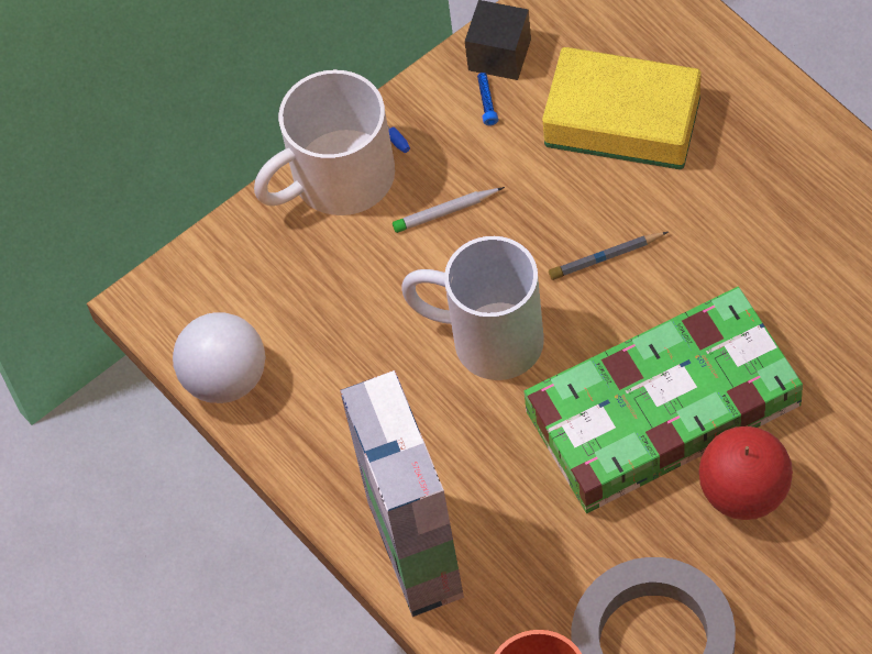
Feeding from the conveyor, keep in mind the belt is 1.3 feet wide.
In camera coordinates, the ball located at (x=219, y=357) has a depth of 6 feet.
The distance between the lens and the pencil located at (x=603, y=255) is 6.4 feet.
